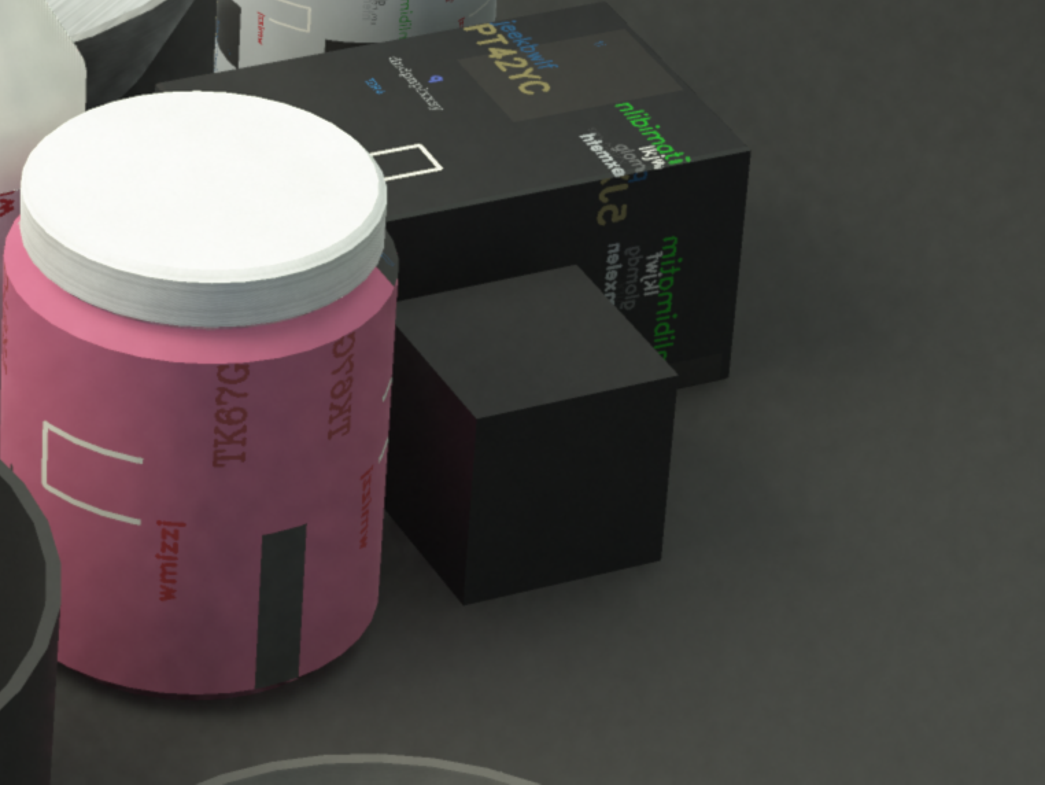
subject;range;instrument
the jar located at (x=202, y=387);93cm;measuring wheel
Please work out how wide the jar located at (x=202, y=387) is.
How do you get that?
Depth ≈ 93.0 cm (as stated)
Edges: (1, 386), (388, 405)
Span in pixels = √((388 − 1)² + (405 − 386)²) = 387 px
Focal length ≈ 5780 px
Actual span = depth × span in pixels ÷ focal length = 93.0 × 387 ÷ 5780 = 6.2 cm
